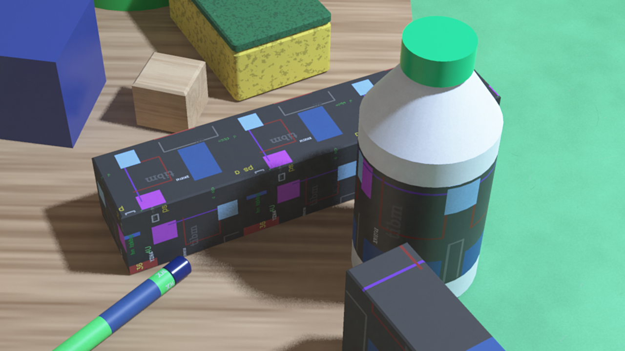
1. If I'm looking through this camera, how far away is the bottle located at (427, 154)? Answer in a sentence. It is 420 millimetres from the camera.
The camera is 420 millimetres from the bottle located at (427, 154).
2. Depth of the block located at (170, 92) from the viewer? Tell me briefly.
548 millimetres from the camera.
